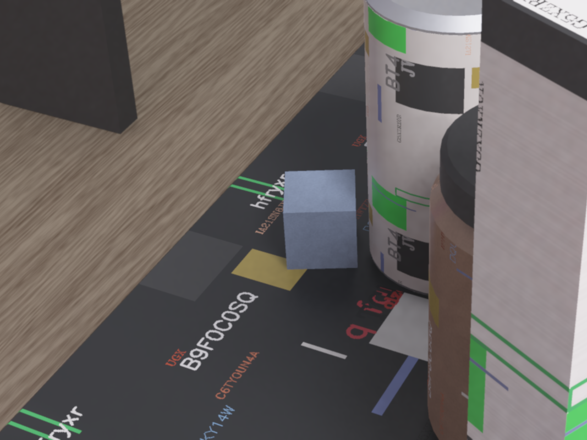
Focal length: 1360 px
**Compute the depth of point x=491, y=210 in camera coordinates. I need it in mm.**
About 323 mm

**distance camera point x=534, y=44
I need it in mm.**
About 286 mm

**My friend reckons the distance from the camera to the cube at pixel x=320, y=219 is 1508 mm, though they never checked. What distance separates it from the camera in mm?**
About 526 mm

